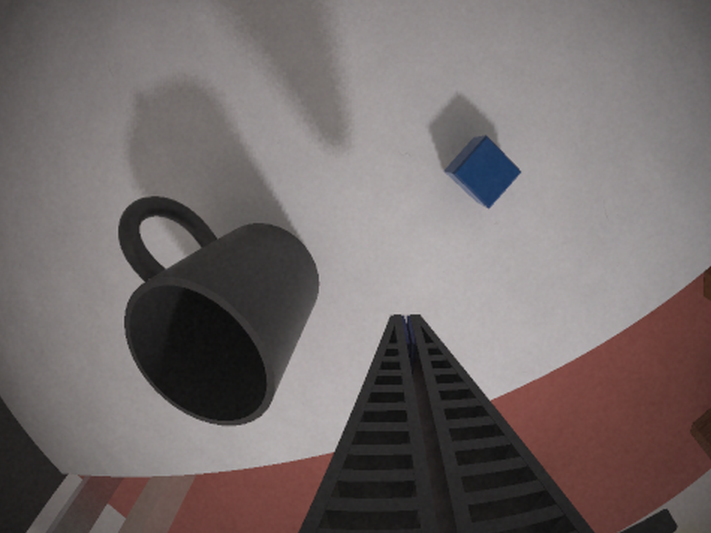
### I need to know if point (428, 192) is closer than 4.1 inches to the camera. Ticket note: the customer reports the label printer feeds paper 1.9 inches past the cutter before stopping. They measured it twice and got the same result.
No.

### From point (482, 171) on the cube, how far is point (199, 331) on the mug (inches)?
6.3 inches.

